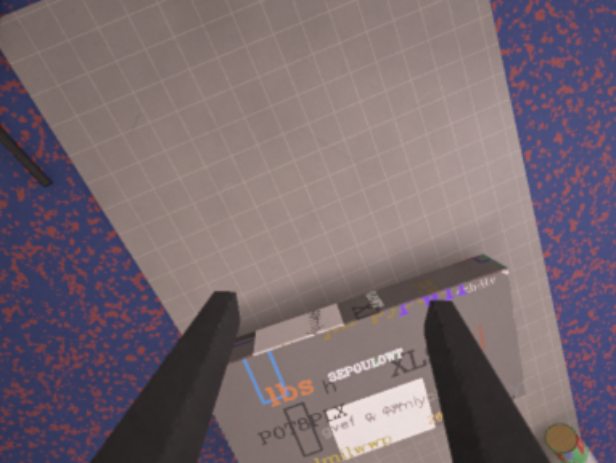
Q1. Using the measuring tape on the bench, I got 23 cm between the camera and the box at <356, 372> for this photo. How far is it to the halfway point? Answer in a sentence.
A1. That would be 11.5 cm.

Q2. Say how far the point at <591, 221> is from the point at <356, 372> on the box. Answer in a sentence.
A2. A string stretched from the point at <356, 372> on the box to the point at <591, 221> would measure 20.4 cm.

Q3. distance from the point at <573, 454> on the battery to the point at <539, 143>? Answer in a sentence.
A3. The segment joining the point at <573, 454> on the battery and the point at <539, 143> has a length of 25.1 cm.

